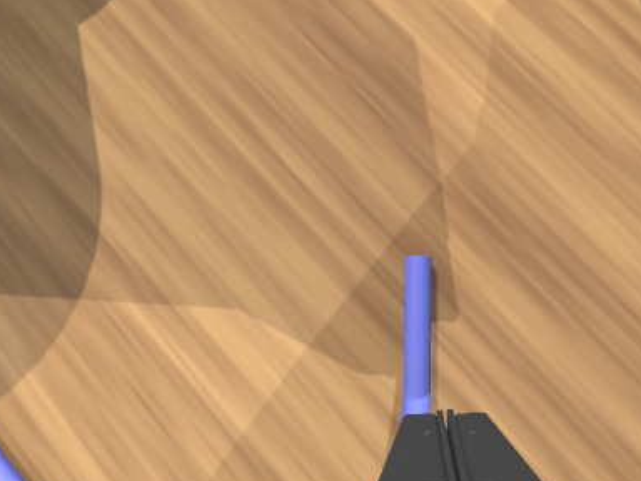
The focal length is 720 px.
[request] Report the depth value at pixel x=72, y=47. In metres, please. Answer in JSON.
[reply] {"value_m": 0.184}
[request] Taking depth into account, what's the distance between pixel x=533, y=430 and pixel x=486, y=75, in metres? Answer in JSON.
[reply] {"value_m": 0.078}
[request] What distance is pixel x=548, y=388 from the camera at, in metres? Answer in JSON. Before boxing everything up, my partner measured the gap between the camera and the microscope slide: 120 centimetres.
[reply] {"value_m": 0.143}
